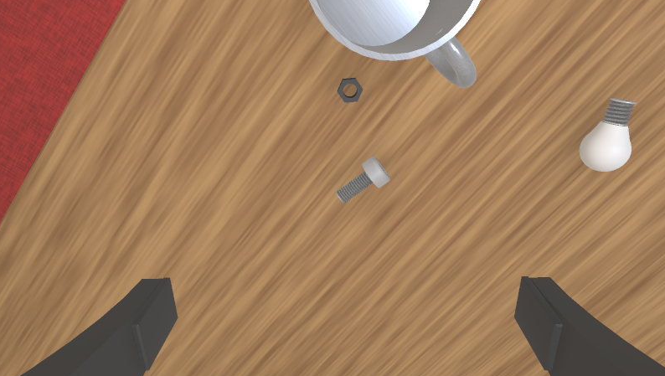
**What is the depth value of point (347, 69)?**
approx. 29.4 cm

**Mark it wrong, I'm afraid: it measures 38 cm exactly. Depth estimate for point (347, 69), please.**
38 cm

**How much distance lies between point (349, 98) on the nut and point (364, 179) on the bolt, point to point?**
approx. 8 cm

